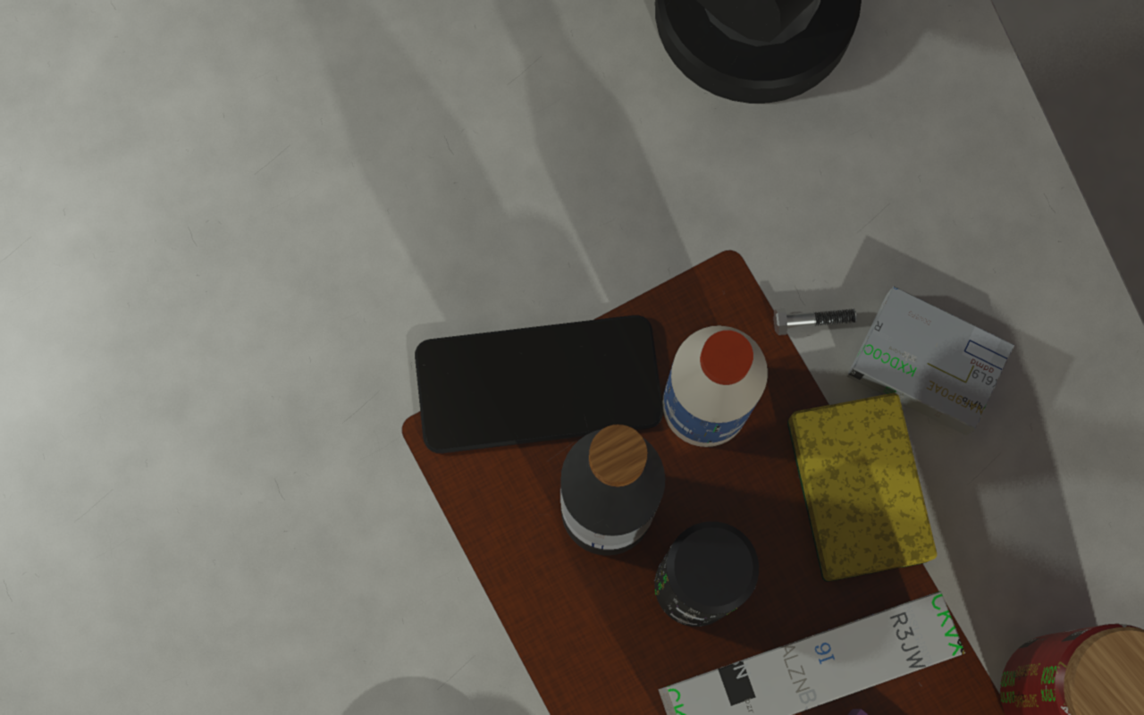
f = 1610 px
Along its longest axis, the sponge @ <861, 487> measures 11 centimeters.
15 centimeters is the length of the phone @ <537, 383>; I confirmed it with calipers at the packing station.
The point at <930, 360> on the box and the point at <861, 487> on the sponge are 9 centimeters apart.
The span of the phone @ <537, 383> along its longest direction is 15 centimeters.
